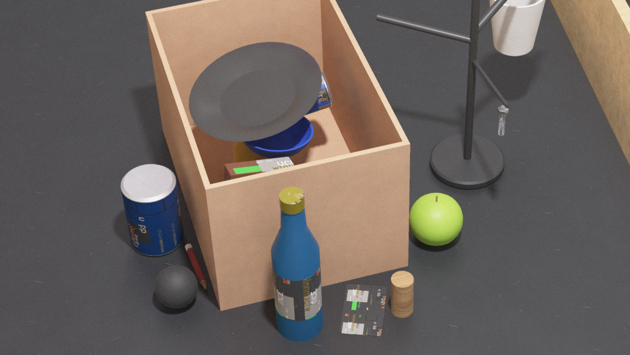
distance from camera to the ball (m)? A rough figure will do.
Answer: approximately 1.7 meters
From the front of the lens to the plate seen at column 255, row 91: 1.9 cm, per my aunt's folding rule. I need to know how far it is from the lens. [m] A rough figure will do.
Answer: I think there's been a mix-up: it looks like 1.9 meters, not 1.9 cm.
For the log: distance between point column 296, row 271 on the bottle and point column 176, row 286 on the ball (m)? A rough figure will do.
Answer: approximately 0.2 meters
